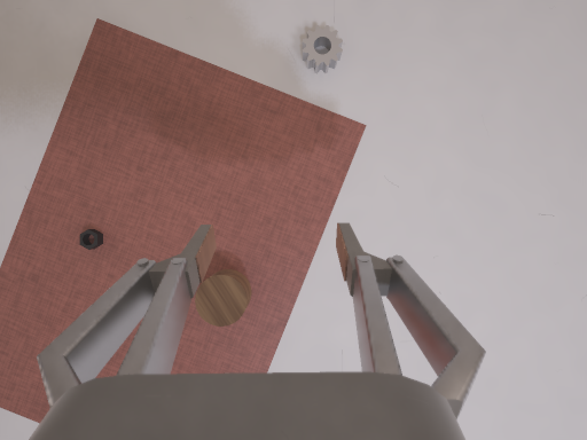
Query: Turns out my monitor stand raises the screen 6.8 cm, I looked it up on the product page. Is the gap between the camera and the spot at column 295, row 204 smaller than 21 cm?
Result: no
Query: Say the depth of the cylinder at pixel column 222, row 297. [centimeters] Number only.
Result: 25.2
